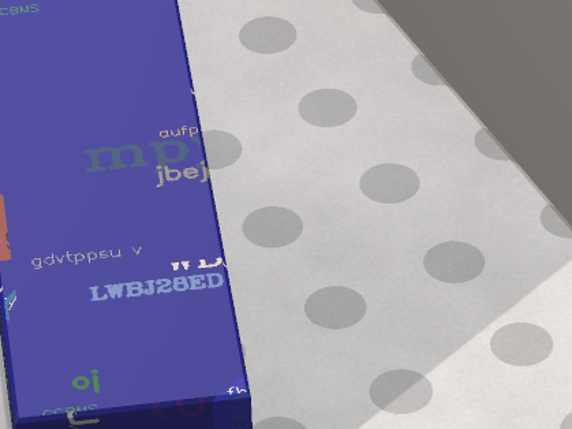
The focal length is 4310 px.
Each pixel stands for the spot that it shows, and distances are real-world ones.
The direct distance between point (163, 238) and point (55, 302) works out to 28mm.
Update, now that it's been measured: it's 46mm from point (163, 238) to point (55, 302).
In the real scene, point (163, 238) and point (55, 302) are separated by 46mm, point to point.
